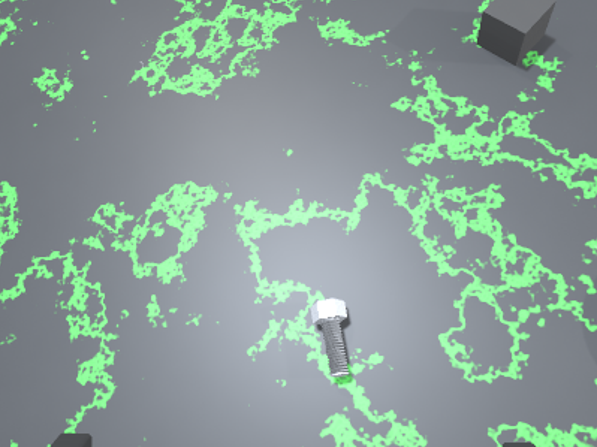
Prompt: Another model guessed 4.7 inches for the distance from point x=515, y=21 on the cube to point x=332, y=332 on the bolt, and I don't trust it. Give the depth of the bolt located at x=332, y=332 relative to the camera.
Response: 8.8 inches.

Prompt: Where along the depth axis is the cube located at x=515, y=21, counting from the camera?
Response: 9.8 inches.

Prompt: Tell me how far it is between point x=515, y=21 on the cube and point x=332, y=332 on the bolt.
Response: 6.2 inches.

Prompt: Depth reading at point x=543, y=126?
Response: 9.9 inches.

